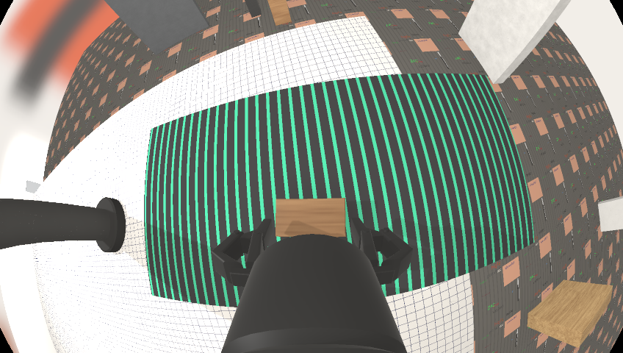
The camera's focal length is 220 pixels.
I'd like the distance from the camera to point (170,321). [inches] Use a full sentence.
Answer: Relative to the camera, point (170,321) sits at a depth of 7.9 in.
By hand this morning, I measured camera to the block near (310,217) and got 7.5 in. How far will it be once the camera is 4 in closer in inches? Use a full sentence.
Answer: Going by the figure you gave, it's 3.5 in.
